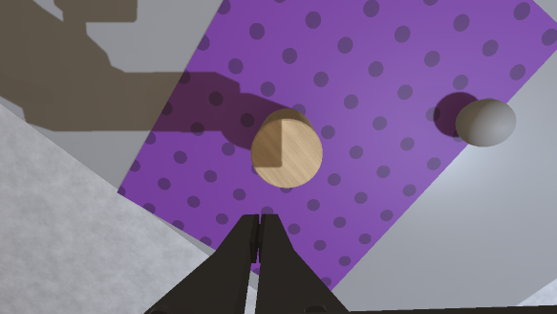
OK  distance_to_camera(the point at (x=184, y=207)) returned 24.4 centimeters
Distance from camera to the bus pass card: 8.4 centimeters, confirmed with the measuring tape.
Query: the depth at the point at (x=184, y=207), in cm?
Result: 24.4
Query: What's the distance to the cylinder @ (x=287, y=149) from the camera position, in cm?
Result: 16.1
